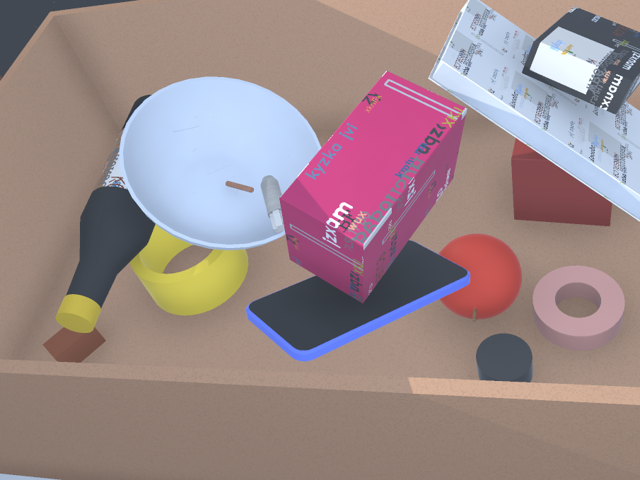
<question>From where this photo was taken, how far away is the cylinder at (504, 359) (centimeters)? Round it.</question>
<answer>51 cm</answer>
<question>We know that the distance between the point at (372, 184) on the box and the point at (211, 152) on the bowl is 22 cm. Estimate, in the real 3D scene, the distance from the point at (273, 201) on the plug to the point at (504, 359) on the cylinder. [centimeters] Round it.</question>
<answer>19 cm</answer>
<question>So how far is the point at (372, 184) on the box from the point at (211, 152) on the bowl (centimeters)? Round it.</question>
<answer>22 cm</answer>
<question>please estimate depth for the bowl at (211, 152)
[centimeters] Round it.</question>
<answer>58 cm</answer>
